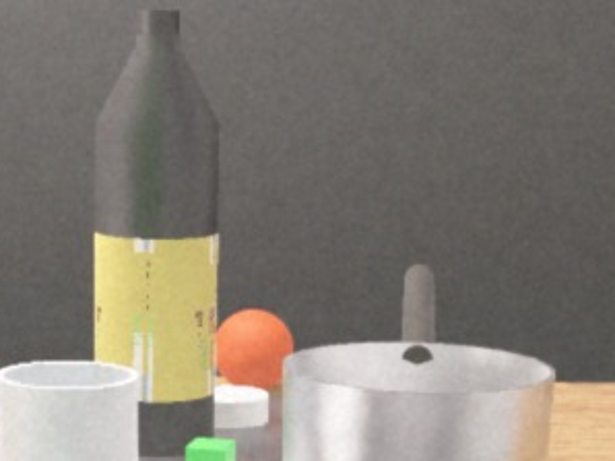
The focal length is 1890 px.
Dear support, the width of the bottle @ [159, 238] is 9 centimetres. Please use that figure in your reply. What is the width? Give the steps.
Physical span = 9.0 cm, as given
Answer: 9.0 cm
